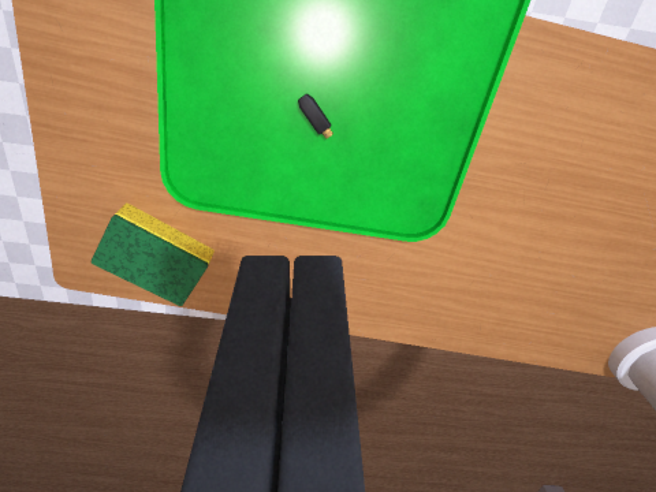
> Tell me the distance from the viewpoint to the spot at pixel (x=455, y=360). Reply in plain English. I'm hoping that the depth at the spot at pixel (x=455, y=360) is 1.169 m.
The camera is 1.55 m from the spot at pixel (x=455, y=360).
